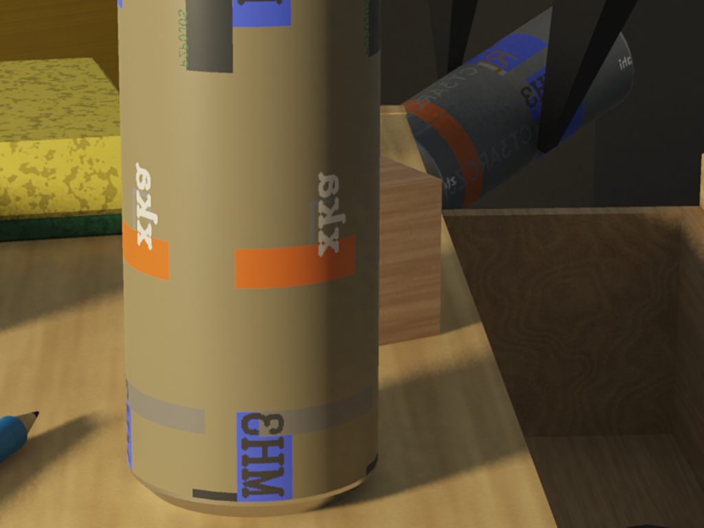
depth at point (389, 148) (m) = 0.852
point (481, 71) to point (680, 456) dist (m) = 0.301
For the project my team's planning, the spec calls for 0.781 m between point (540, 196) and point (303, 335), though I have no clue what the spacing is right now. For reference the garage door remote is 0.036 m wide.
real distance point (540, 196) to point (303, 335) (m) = 1.533
